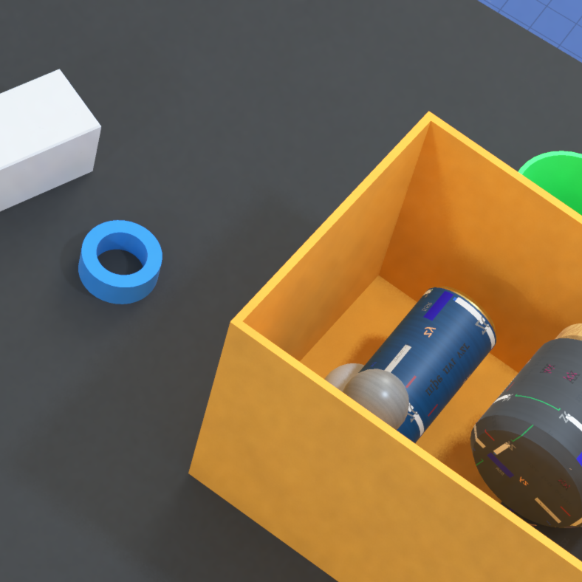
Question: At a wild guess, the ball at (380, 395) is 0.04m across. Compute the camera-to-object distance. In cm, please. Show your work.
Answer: Physical span ≈ 3.6 cm
Endpoints: (356, 375), (407, 411)
Span in pixels = √((407 - 356)² + (411 - 375)²) = 62 px
Focal length ≈ 3170 px
Distance from the camera = focal length · physical span / span in pixels = 3170 · 3.6 / 62 = 184.1 cm
